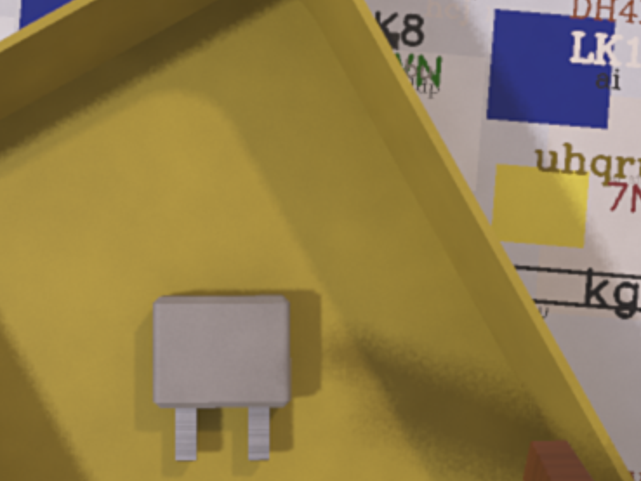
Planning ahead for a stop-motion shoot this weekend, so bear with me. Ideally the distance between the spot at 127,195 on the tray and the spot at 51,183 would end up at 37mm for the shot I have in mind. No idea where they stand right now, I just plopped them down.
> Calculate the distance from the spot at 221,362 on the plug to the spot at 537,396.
Roughly 95mm.
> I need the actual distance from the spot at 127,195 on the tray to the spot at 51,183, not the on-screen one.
Roughly 24mm.
